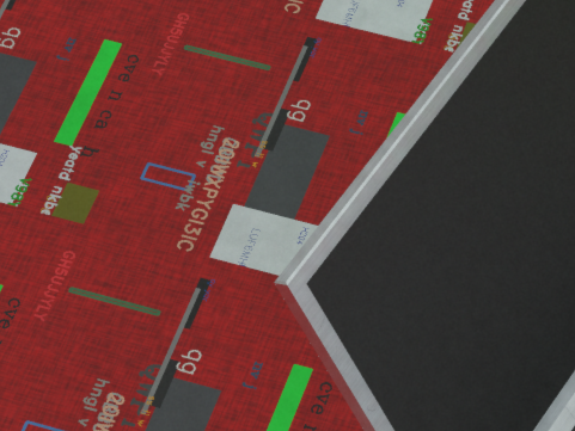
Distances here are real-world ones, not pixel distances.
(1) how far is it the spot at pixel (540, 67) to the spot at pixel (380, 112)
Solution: Roughly 118 cm in a straight line.
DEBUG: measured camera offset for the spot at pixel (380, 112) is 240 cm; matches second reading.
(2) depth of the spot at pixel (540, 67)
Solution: It's 124 cm away.
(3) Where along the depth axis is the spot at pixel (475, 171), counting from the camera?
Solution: Depth: 122 cm.
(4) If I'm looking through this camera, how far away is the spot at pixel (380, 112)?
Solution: The depth is 240 cm.
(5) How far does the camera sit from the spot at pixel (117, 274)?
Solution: 231 cm.
